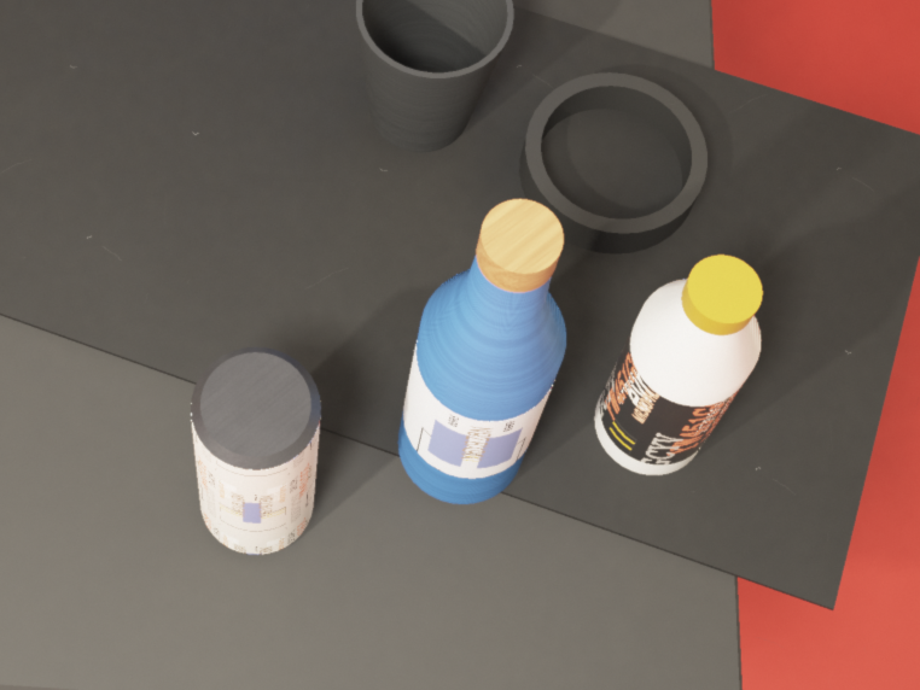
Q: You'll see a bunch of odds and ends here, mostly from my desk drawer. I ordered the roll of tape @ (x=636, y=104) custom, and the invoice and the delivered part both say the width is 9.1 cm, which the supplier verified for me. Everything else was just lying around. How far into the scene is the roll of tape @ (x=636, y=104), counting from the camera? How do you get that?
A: True size ≈ 9.1 cm (from the question)
Endpoints: (527, 127), (696, 199)
Size in pixels = √((696 − 527)² + (199 − 127)²) = 184 px
Focal length ≈ 1810 px
Depth = focal length × true size ÷ size in pixels = 1810 × 9.1 ÷ 184 = 89.5 cm
